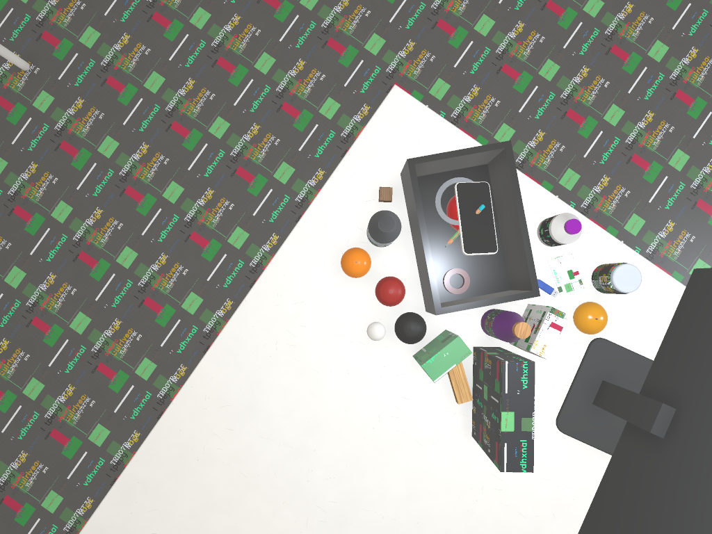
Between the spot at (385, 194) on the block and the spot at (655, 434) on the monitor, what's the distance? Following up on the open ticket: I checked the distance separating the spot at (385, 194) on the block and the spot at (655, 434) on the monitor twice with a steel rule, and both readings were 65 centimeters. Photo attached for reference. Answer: 65 centimeters
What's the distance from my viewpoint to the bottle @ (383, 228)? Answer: 115.5 centimeters
